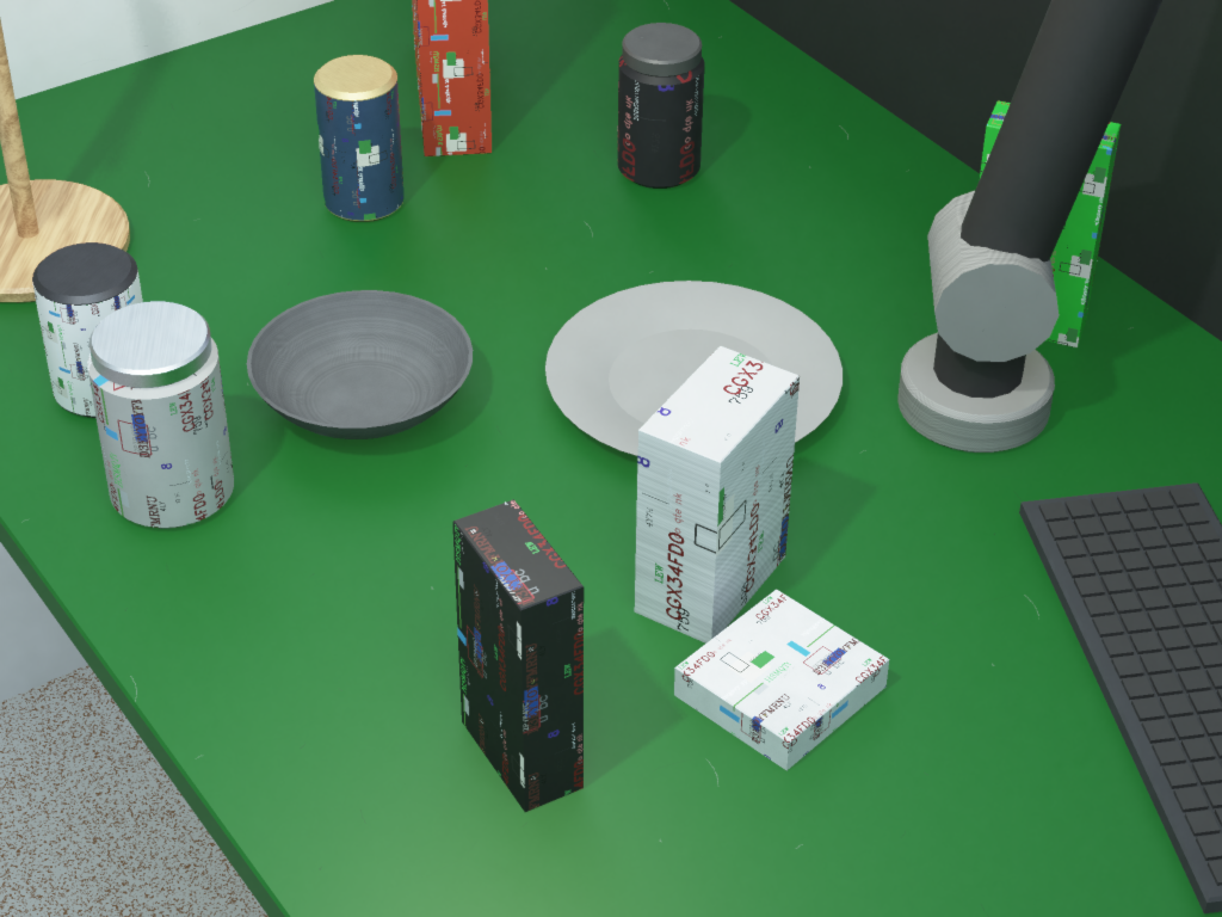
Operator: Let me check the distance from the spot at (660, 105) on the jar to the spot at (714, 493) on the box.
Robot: Around 0.53 m.
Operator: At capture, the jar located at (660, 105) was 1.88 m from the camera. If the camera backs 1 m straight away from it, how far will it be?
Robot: 2.88 m.
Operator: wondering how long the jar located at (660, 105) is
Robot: Around 0.13 m.
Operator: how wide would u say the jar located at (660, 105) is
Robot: Around 0.07 m.
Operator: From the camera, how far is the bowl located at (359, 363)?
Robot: Around 1.75 m.
